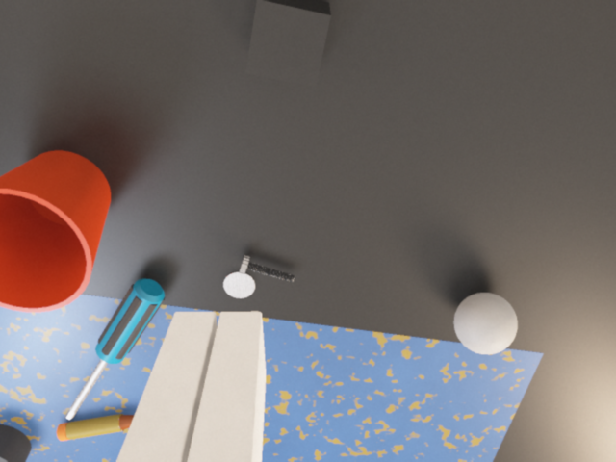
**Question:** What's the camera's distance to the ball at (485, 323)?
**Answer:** 415 millimeters

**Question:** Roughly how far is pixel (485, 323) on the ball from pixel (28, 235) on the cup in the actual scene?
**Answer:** 313 millimeters

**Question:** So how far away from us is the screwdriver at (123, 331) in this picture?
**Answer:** 440 millimeters

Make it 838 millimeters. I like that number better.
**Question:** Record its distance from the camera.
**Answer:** 440 millimeters

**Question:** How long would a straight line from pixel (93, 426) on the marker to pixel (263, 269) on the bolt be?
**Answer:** 215 millimeters

